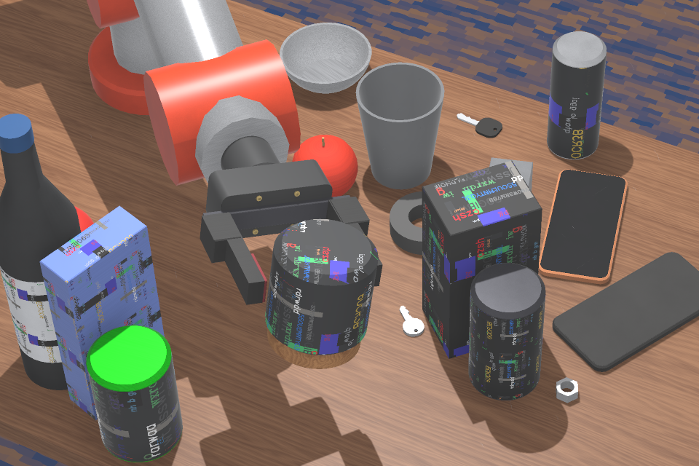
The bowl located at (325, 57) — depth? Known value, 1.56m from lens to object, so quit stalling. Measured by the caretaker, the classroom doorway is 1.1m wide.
1.56m
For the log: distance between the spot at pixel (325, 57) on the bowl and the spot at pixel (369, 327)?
0.29m
